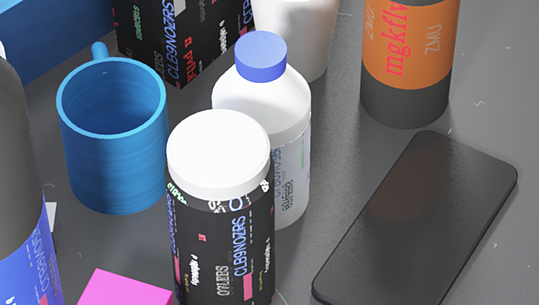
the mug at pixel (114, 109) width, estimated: 65mm
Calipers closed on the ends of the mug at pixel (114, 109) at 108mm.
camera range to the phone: 987mm
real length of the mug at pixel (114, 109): 108mm
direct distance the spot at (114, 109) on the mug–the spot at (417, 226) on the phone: 210mm
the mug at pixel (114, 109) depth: 1022mm
